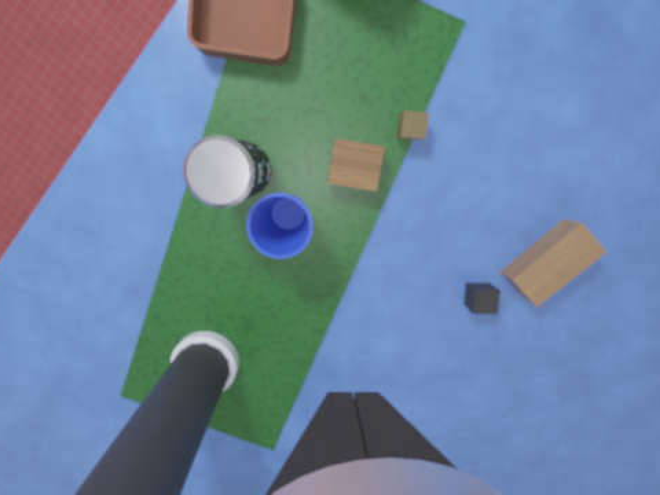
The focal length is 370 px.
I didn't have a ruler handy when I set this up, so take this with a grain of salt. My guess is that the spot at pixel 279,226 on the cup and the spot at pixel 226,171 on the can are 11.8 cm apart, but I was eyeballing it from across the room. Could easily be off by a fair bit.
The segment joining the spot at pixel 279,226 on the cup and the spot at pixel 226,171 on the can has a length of 14.2 cm.
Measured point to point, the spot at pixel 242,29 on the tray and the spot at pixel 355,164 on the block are 19.8 cm apart.
